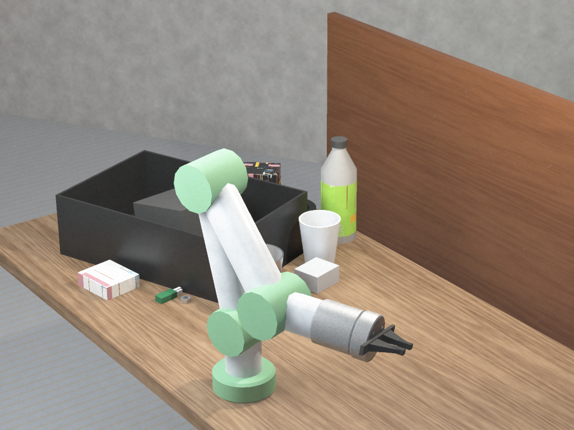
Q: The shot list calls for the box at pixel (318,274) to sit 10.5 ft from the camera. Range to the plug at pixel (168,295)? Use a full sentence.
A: In camera coordinates, the plug at pixel (168,295) has a depth of 8.2 ft.
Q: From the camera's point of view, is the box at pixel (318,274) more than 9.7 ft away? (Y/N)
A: N
